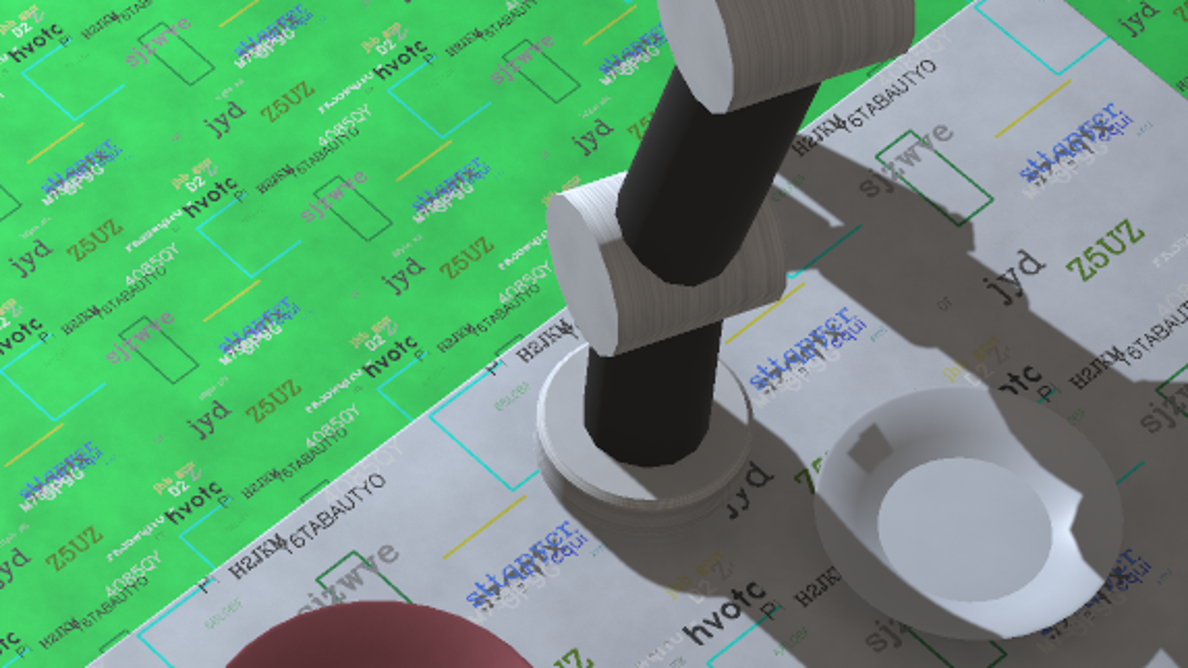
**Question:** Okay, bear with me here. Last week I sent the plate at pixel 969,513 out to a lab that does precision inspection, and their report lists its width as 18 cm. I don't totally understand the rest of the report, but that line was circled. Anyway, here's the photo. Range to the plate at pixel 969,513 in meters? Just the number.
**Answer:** 4.27

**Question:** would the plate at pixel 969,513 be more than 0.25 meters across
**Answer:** no

